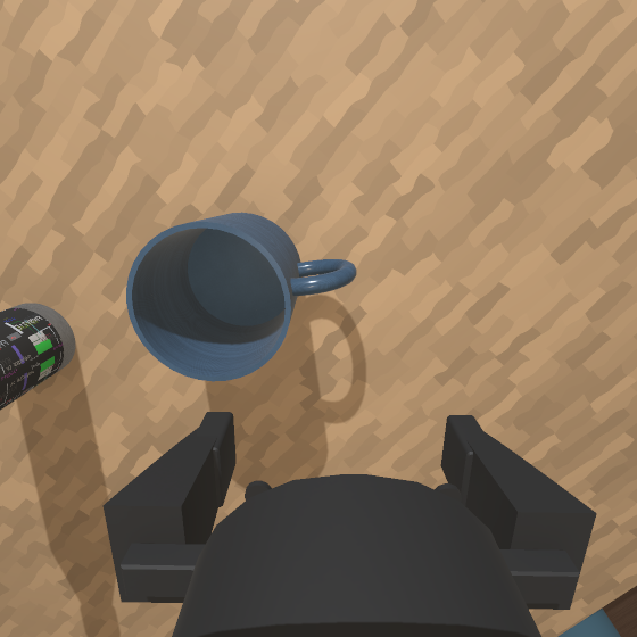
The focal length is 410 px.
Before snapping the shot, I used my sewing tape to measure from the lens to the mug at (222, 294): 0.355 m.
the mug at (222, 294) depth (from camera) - 0.355 m
